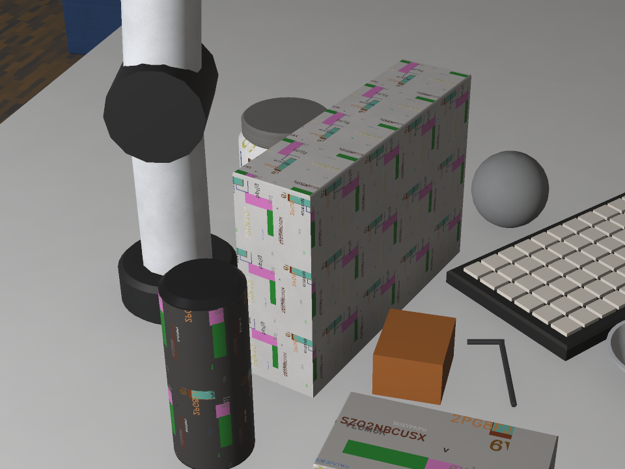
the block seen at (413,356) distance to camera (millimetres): 765
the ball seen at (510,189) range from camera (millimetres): 934
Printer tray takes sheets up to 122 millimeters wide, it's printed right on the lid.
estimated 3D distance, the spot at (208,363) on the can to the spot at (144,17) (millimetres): 240
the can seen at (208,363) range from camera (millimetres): 671
